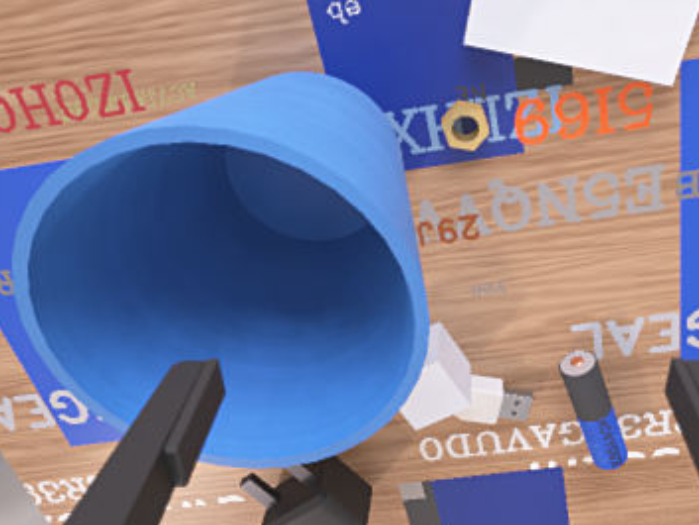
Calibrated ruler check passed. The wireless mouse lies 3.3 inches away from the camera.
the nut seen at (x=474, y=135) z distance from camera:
7.8 inches
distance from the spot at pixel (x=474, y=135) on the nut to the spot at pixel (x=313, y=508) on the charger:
6.1 inches
